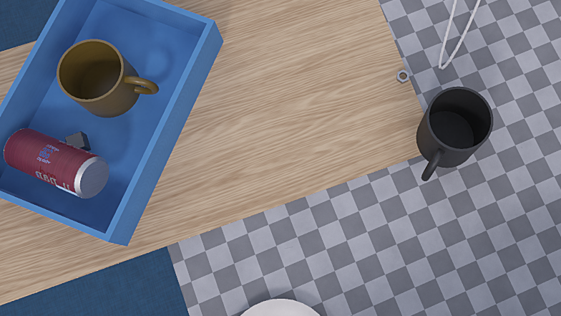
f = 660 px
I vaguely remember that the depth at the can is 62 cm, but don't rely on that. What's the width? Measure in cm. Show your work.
Depth ~ 80.3 cm
Edges: (47, 182), (65, 142)
Apparent size = sqrt((65 - 47)**2 + (182 - 142)**2) = 44 px
Physical size = depth * apparent size / focal length = 80.3 * 44 / 660 = 5.4 cm
